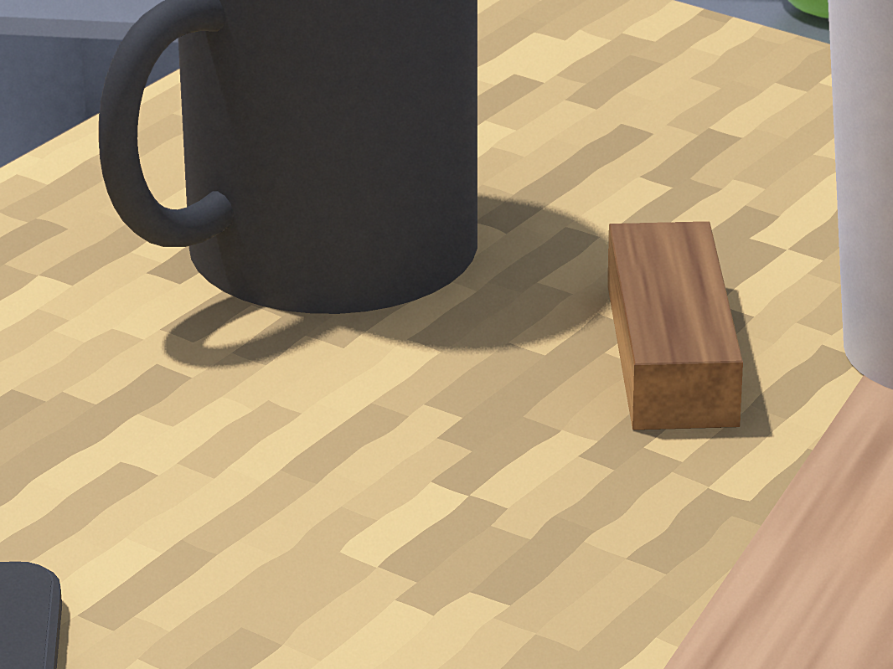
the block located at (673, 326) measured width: 0.03 metres
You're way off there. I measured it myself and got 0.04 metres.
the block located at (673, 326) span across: 0.04 metres
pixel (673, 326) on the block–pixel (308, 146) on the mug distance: 0.14 metres
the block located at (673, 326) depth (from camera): 1.09 metres
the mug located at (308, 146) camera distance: 1.11 metres
